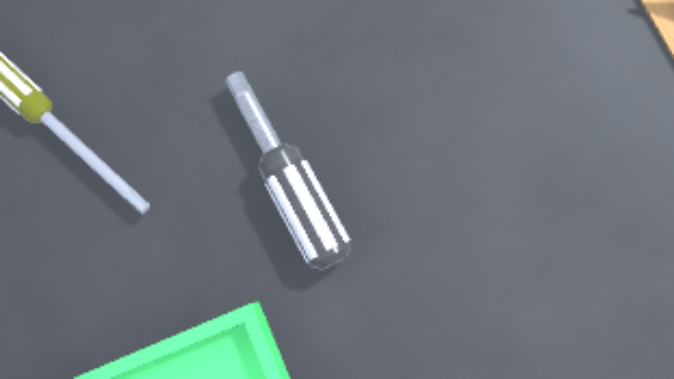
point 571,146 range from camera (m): 0.341
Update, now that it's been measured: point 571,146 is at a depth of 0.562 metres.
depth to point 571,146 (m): 0.562
